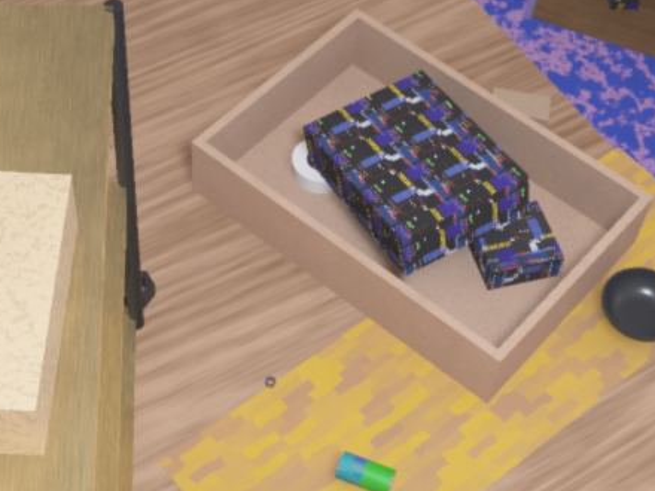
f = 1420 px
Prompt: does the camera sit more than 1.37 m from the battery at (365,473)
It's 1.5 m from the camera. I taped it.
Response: Yes.

